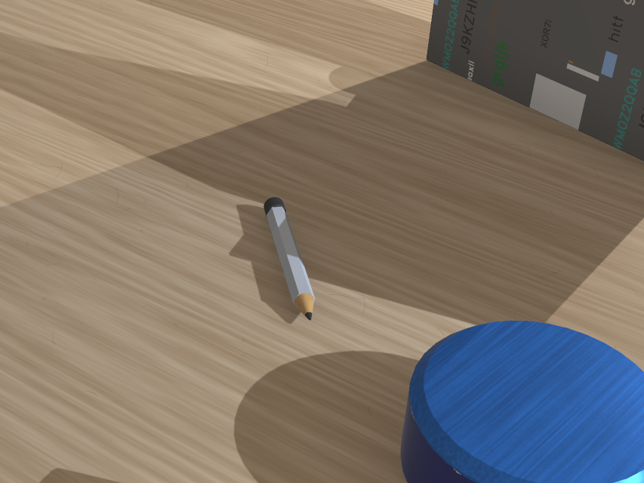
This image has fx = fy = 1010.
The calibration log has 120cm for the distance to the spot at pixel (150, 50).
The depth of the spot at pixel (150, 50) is 120cm.
